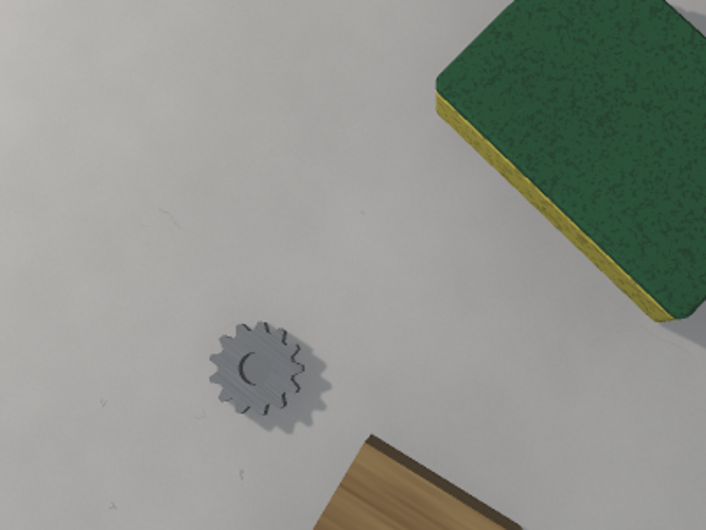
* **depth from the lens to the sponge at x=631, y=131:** 0.278 m
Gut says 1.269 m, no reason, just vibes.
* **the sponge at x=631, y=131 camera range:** 0.278 m
